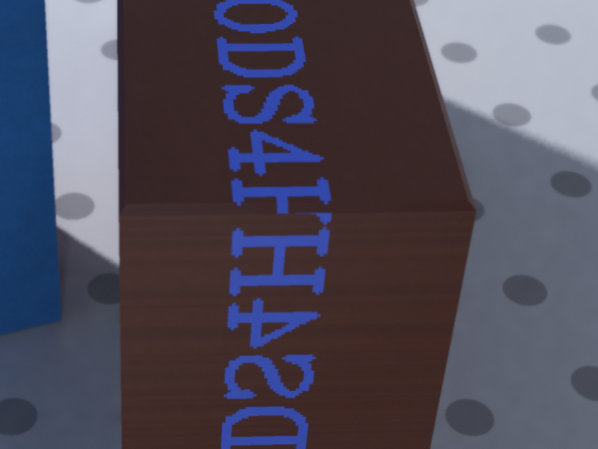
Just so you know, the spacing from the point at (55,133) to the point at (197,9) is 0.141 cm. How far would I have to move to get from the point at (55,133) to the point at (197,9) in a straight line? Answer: It looks closer to 0.141 metres, so I'd double-check that 0.141 cm.
